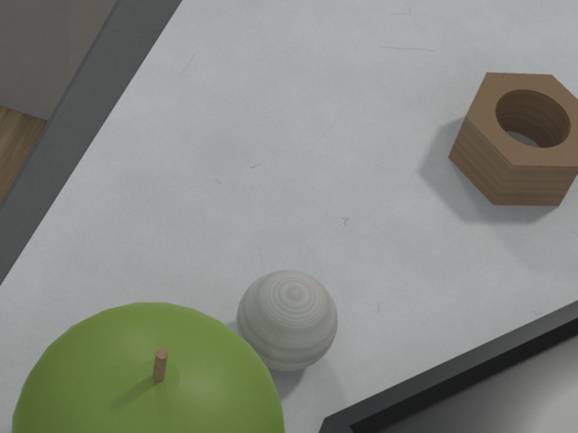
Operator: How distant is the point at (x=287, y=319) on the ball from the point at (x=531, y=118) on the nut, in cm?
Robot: 12.8 centimeters
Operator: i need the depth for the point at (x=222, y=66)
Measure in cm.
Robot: 37.7 centimeters
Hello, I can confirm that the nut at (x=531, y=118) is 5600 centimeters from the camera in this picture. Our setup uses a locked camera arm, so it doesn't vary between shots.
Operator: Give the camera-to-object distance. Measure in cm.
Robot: That 5600 centimeters doesn't fit this picture. I'd estimate 37.4 centimeters.
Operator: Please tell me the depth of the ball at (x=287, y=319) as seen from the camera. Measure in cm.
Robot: 29.2 centimeters
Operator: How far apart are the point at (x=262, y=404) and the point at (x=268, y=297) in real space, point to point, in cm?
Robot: 4.9 centimeters
